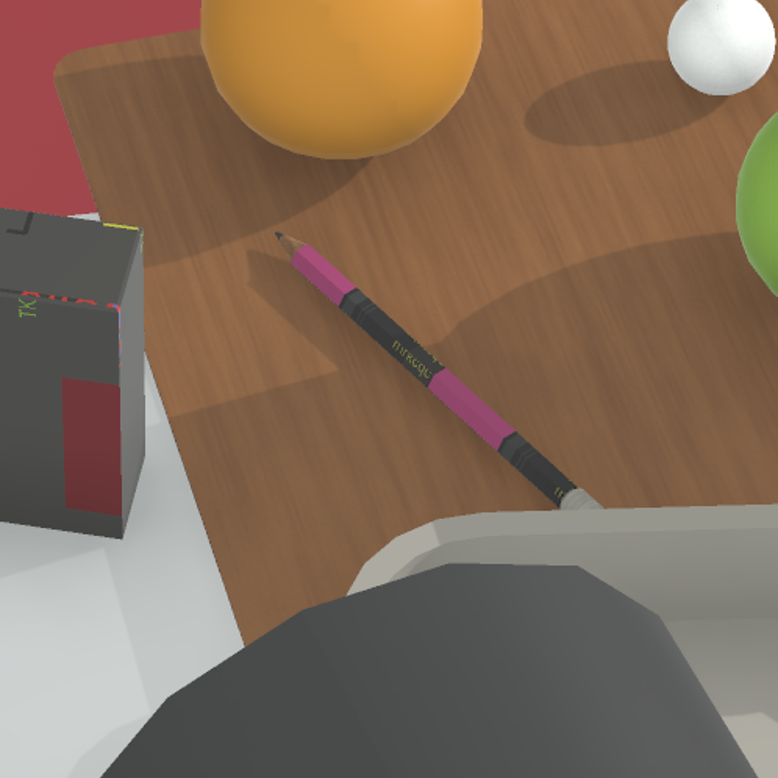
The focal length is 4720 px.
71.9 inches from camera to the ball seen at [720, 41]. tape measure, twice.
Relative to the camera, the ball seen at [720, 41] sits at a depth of 71.9 inches.
